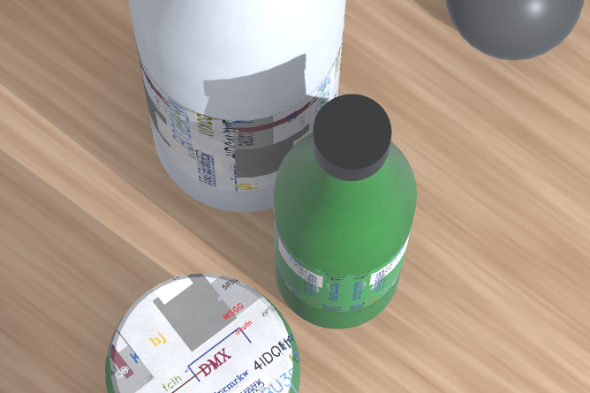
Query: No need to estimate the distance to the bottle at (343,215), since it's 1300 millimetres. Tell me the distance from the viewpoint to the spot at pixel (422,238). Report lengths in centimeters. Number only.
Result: 153.9
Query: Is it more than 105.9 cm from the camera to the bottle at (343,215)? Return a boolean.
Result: true
